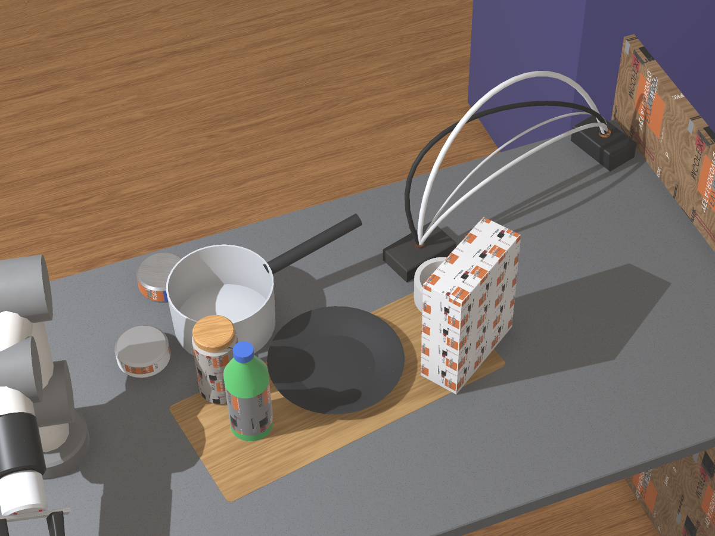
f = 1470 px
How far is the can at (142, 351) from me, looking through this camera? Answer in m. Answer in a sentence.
Its depth is about 2.3 metres.
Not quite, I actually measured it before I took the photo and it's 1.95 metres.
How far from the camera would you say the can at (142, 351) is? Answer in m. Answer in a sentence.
That's given as 1.95 metres.
